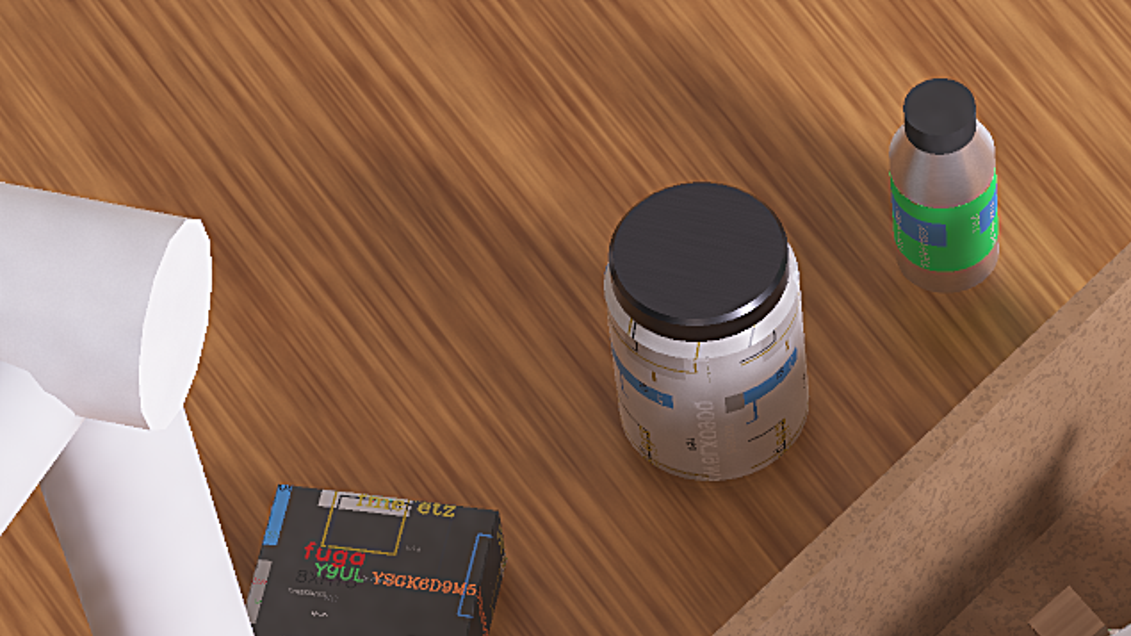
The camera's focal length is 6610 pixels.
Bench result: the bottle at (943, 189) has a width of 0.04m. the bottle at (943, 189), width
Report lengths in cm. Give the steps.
True span = 4.0 cm (as stated)
There's nothing to calculate: the width is 4.0 cm.
